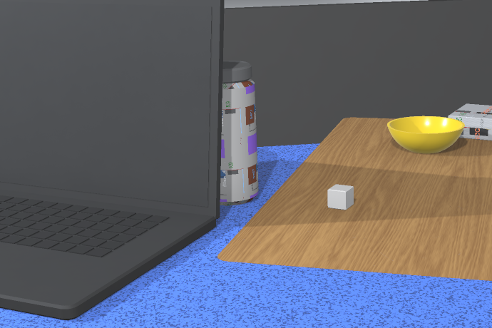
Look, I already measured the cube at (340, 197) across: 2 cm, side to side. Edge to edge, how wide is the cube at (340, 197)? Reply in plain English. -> The span of the cube at (340, 197) from edge to edge is 2 cm.
